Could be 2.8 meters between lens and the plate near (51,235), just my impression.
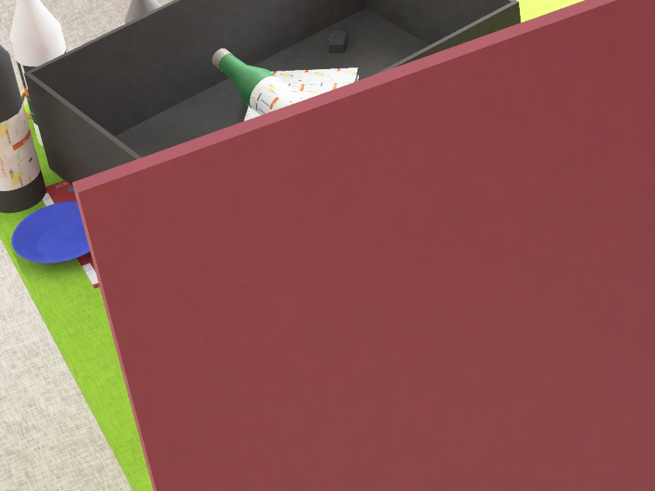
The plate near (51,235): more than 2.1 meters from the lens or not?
Yep.
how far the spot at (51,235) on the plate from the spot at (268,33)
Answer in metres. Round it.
~0.5 meters.
